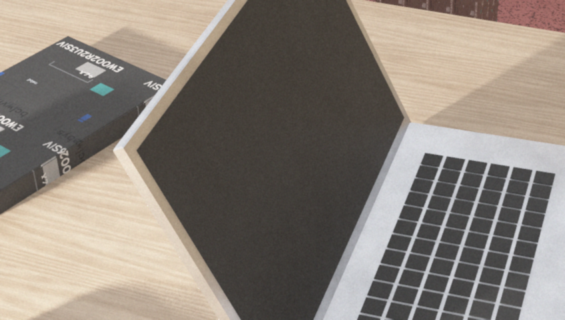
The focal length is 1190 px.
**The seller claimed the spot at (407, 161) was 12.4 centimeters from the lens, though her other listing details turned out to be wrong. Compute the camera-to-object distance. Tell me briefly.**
Maybe 101.3 centimeters.

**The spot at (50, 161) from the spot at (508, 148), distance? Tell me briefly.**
Estimated: 39.4 centimeters.

